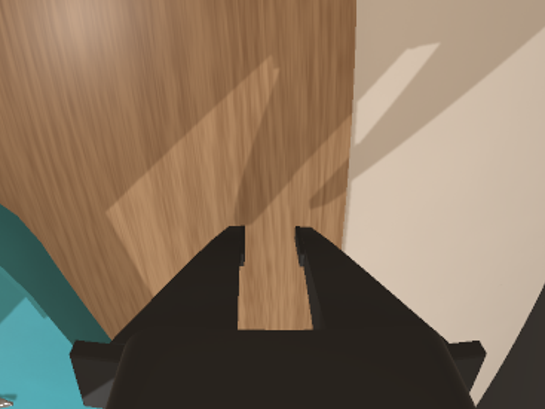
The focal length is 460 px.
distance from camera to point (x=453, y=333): 281 millimetres.
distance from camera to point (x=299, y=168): 163 millimetres.
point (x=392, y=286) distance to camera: 227 millimetres.
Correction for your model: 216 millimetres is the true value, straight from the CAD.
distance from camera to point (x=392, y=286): 216 millimetres.
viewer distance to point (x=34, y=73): 111 millimetres.
